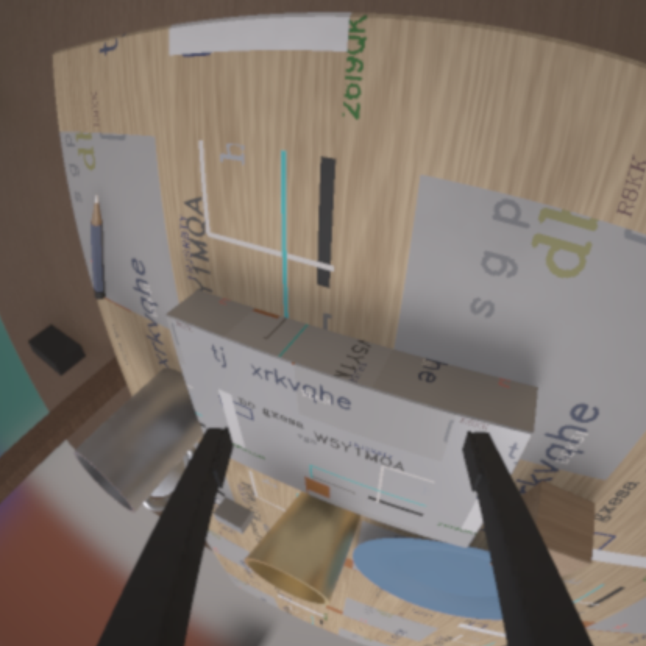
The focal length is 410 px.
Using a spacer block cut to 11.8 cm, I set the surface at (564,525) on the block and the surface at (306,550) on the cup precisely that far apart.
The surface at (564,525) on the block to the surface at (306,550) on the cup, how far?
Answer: 11.8 cm
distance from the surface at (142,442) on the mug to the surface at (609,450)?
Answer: about 22.2 cm
